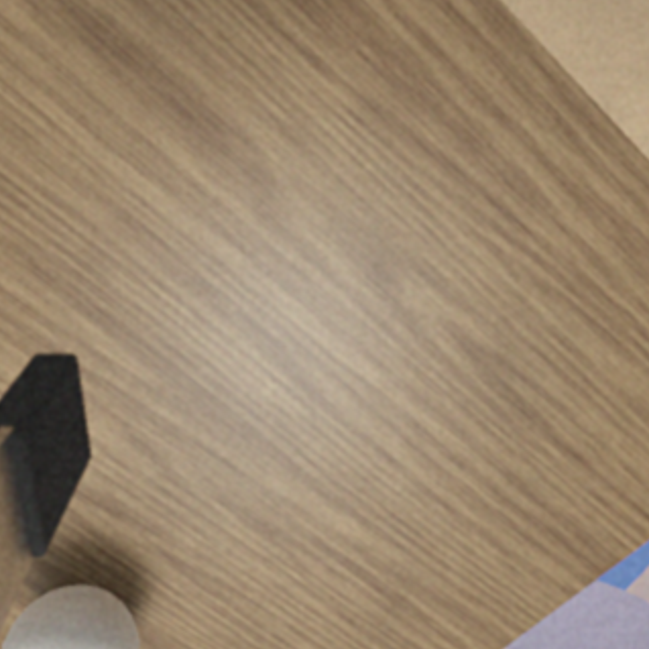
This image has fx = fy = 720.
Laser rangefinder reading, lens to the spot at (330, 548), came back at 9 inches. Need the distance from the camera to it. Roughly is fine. 9 inches.
